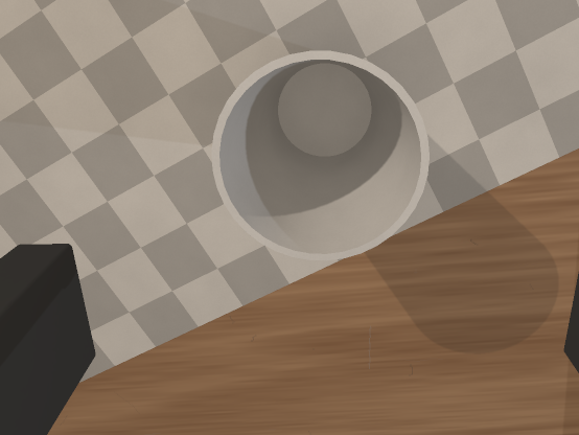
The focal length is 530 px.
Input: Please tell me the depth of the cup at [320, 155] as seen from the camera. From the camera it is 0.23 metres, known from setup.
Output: 0.23 metres
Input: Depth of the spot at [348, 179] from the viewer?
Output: approximately 0.205 metres
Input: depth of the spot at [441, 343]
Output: approximately 0.266 metres
